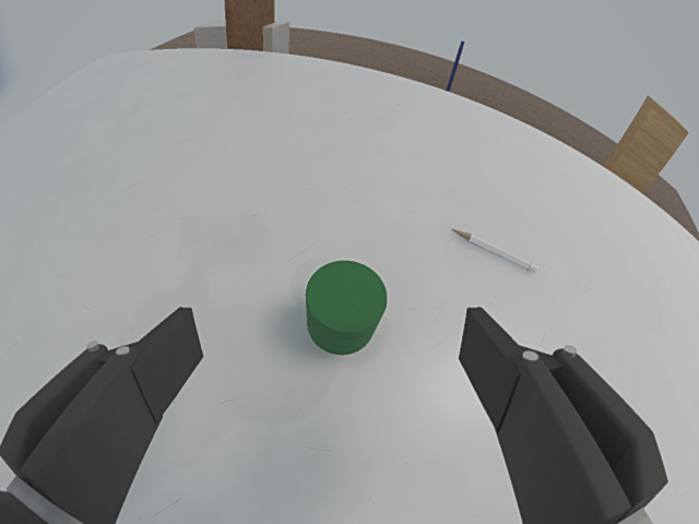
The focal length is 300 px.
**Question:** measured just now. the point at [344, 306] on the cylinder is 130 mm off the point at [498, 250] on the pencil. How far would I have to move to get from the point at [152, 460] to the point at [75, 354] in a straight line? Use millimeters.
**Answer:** 84 mm

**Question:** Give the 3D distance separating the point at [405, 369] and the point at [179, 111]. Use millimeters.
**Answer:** 339 mm

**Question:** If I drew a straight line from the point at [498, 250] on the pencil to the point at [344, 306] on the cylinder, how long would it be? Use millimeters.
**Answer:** 130 mm

